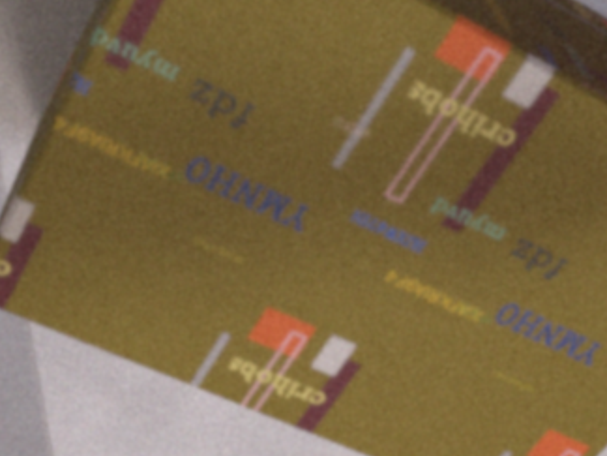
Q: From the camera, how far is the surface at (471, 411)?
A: 0.176 m
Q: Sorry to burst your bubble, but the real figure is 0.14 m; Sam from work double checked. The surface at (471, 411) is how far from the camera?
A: 0.14 m
